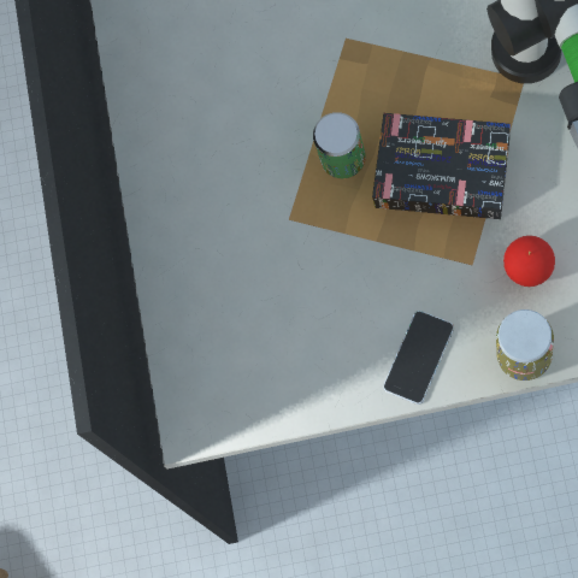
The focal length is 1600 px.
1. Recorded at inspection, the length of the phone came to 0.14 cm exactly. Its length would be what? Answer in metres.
Roughly 0.14 m. The 0.14 cm figure must have the wrong number or unit.
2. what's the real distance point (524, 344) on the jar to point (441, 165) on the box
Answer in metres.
0.34 m
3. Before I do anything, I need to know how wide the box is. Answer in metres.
0.2 m
